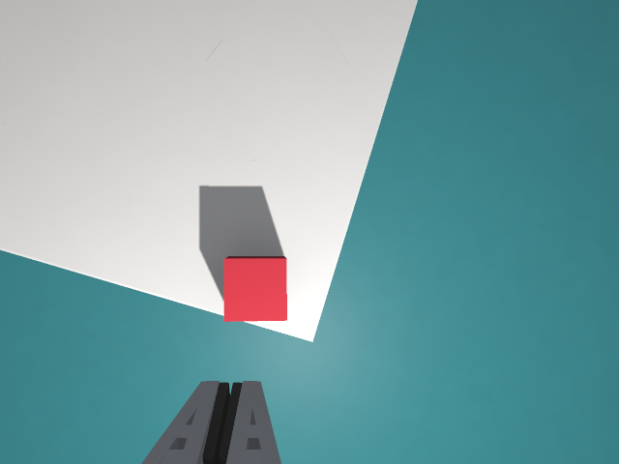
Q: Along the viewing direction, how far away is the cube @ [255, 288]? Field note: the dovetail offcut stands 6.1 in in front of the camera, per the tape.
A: Depth: 14.6 in.
